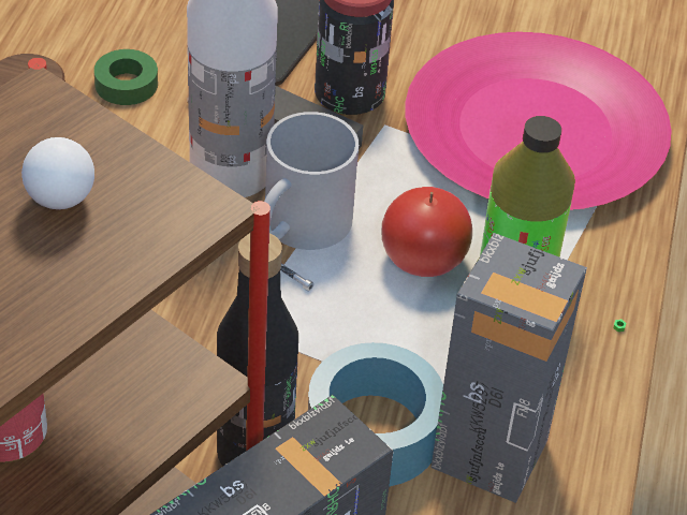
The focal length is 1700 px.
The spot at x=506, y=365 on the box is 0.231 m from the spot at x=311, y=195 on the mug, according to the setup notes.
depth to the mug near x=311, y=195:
1.112 m
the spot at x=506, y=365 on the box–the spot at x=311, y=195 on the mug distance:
0.231 m
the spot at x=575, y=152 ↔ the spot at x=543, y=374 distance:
0.335 m
